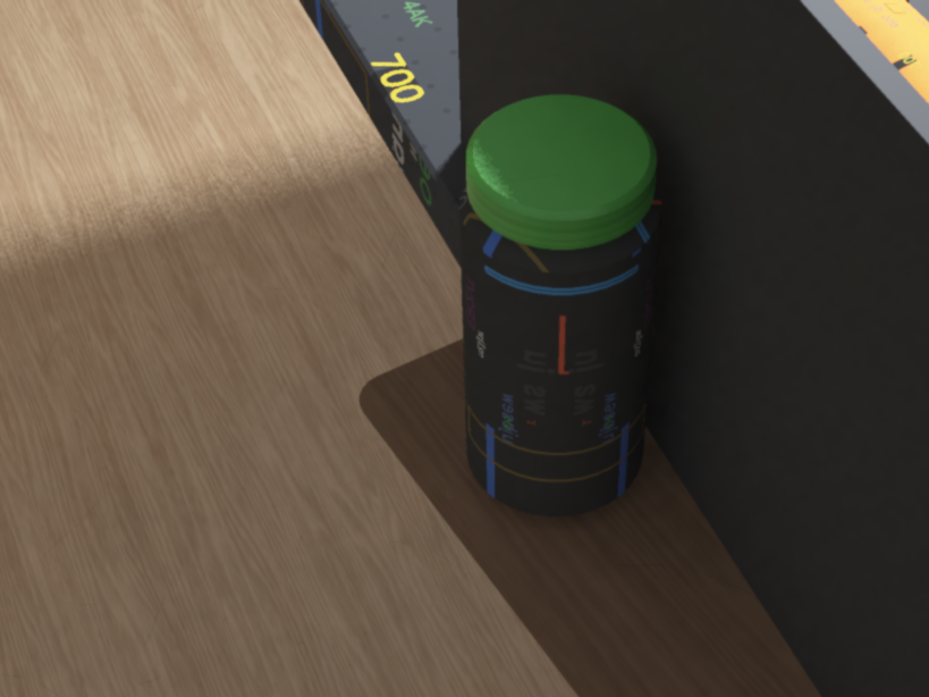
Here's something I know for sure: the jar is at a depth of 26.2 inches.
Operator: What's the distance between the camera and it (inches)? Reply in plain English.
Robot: From what you told me, 26.2 inches.
